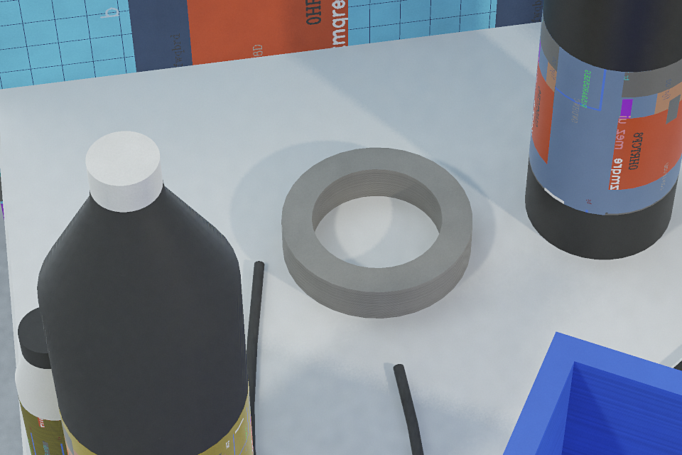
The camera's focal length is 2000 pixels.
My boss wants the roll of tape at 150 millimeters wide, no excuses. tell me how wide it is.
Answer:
110 millimeters
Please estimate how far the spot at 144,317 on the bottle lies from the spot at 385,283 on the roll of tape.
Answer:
320 millimeters
